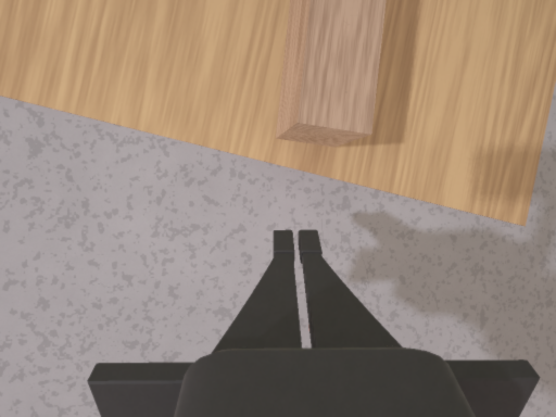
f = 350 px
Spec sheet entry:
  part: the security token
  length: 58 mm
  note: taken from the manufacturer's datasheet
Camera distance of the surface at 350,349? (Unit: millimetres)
76

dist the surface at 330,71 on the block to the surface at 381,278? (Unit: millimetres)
152

